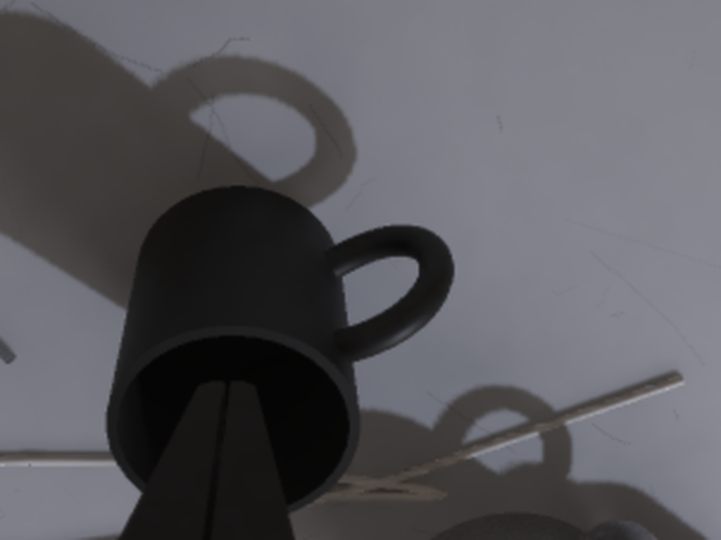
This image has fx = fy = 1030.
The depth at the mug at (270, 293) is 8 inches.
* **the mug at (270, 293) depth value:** 8 inches
